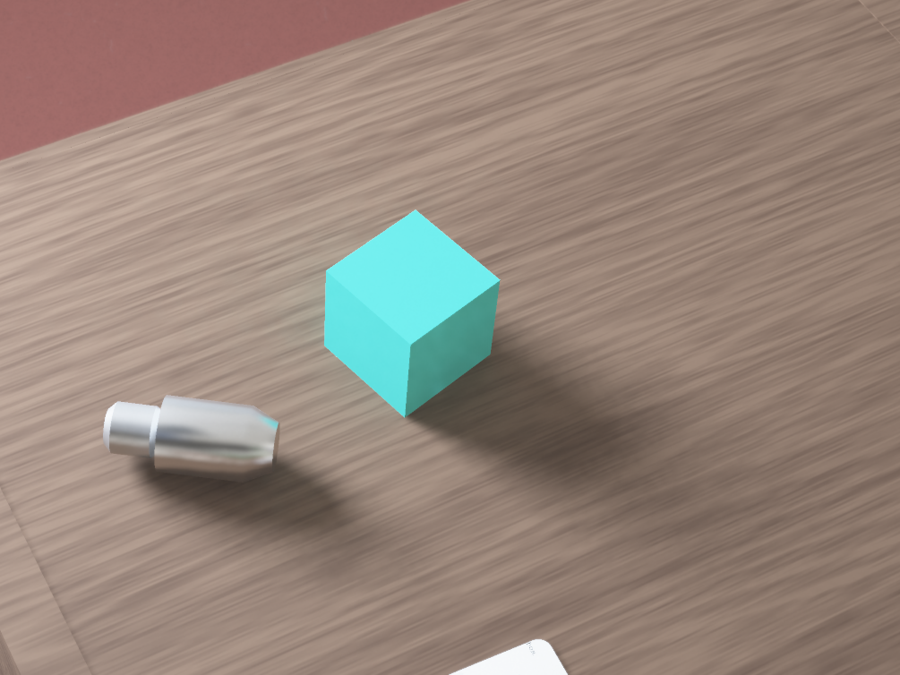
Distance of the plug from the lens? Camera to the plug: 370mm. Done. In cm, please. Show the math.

Depth ≈ 37.0 cm (your figure)
No estimate is needed, so the answer is 37.0 cm.
